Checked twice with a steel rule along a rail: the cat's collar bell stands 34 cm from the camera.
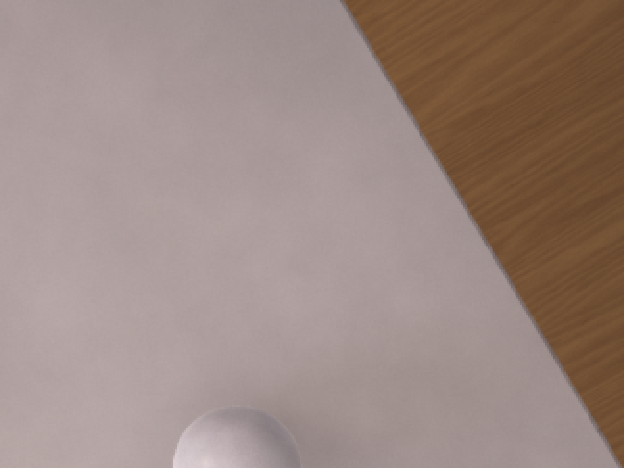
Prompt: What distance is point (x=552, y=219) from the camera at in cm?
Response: 116.6

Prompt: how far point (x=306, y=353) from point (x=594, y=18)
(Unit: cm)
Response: 94.2

